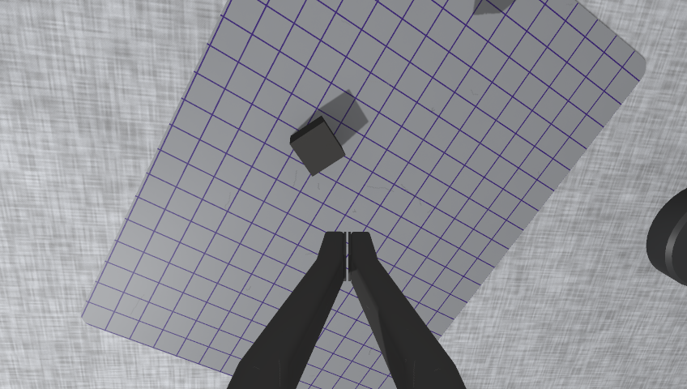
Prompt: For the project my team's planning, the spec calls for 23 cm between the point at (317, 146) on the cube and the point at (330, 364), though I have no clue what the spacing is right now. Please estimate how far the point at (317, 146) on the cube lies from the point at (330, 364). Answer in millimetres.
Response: 202 millimetres

